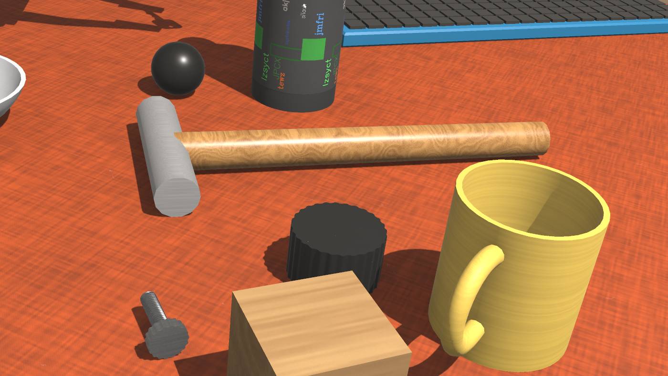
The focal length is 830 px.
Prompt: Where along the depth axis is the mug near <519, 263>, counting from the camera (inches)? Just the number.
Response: 14.6

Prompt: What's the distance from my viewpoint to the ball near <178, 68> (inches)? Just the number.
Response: 23.7

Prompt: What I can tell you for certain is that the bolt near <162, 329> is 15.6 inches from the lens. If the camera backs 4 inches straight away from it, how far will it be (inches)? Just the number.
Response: 19.6

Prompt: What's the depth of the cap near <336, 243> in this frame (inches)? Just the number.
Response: 17.9

